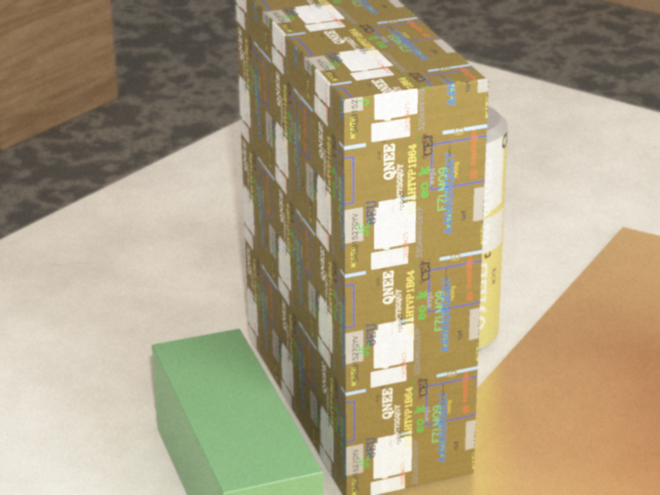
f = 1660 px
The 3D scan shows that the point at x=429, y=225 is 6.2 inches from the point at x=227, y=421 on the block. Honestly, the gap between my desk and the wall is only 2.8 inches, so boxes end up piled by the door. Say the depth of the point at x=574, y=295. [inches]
Depth: 45.6 inches.

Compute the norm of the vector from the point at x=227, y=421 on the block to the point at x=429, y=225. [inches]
It comes to 6.2 inches.

